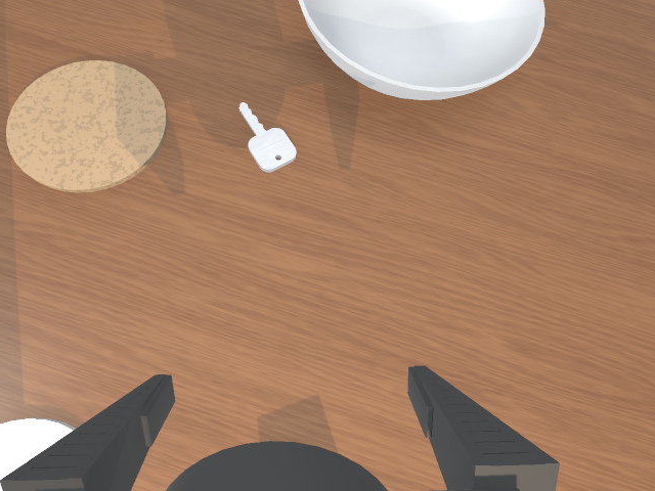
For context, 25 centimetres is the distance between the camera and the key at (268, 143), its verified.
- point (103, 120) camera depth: 24 centimetres
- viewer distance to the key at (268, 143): 25 centimetres
